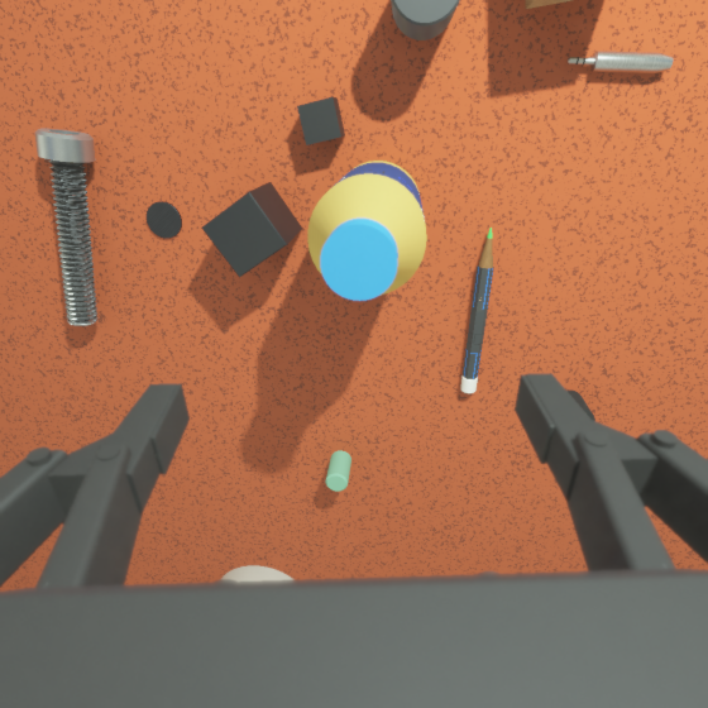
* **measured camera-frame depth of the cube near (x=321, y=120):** 0.278 metres
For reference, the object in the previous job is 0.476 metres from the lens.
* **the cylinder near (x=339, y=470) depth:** 0.375 metres
